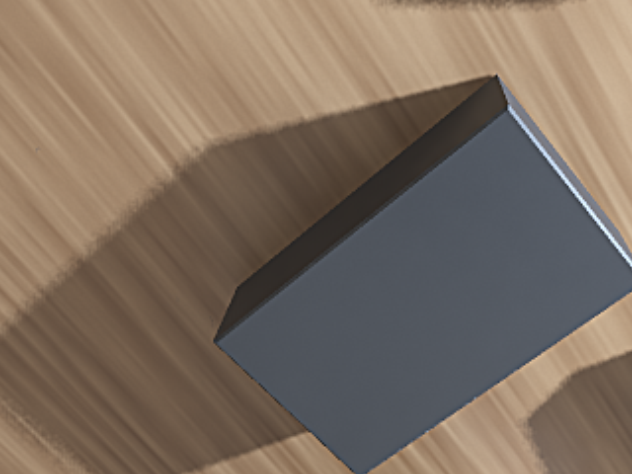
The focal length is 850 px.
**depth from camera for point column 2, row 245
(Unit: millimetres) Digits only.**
263

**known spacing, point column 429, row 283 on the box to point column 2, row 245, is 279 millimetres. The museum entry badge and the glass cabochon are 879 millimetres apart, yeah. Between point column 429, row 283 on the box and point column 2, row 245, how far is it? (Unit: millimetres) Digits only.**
279

